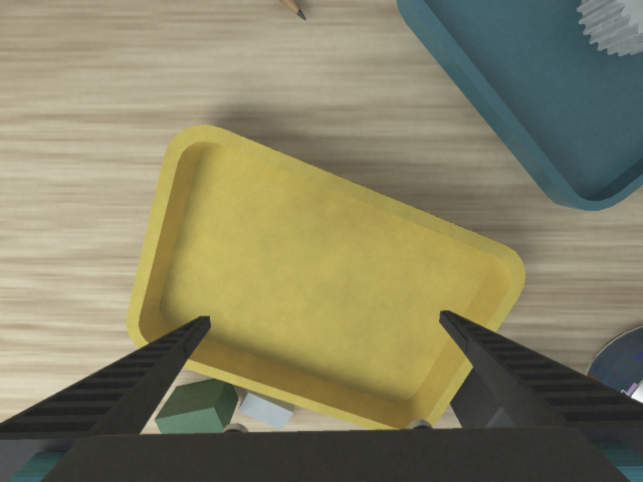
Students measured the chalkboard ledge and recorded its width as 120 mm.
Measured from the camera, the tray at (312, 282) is 178 mm away.
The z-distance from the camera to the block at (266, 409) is 197 mm.
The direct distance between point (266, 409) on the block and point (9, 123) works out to 237 mm.
